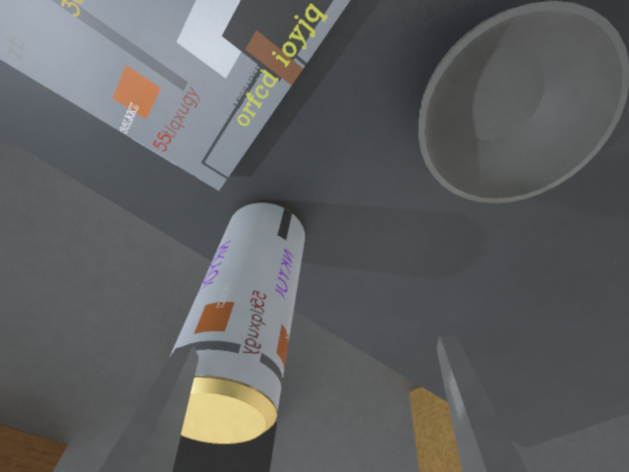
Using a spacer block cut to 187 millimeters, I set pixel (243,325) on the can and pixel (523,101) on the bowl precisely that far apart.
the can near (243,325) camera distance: 169 millimeters
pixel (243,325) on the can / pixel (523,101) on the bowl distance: 187 millimeters
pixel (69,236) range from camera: 1492 millimeters
